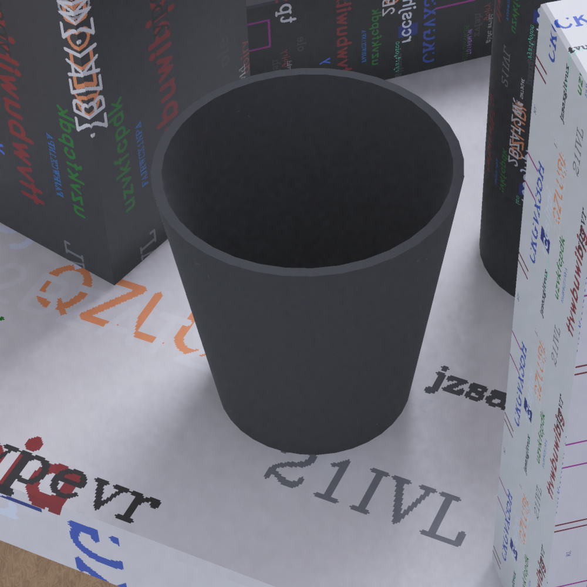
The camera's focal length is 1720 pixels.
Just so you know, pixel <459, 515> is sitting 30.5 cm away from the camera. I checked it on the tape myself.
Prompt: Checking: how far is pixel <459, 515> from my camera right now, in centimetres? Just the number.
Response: 30.5

